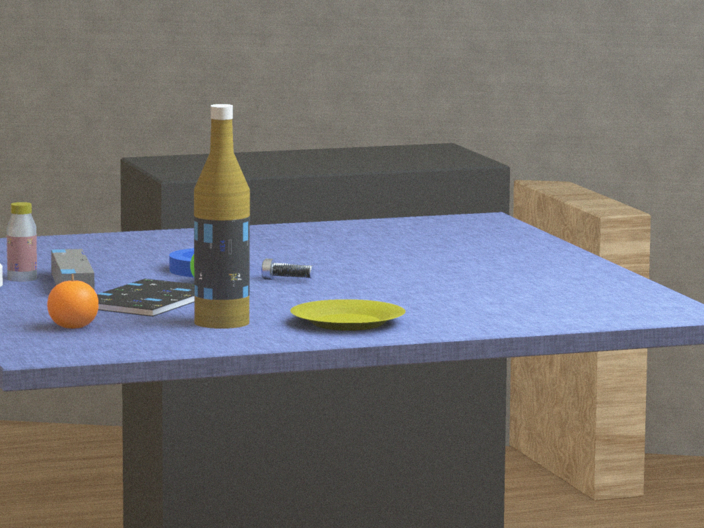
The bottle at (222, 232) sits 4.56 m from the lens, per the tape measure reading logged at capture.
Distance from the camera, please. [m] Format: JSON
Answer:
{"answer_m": 4.56}
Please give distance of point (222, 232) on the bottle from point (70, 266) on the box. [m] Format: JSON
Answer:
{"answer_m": 0.39}
